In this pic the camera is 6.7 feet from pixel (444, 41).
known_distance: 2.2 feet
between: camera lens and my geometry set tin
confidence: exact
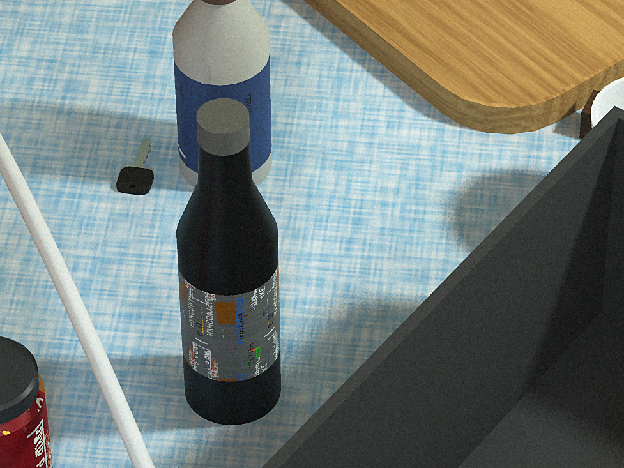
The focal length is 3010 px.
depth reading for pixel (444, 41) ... 6.7 feet
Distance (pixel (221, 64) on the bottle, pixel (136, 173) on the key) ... 0.4 feet
